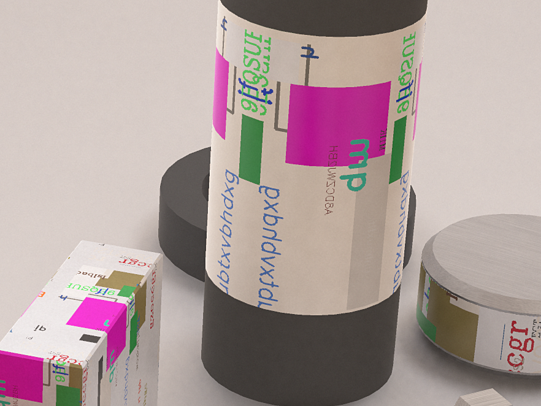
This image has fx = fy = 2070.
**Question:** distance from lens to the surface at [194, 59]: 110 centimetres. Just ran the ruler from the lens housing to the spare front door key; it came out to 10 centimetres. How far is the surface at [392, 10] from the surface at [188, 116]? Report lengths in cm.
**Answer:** Straight line: 31.9 centimetres.

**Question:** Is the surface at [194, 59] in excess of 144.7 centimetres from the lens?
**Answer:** No

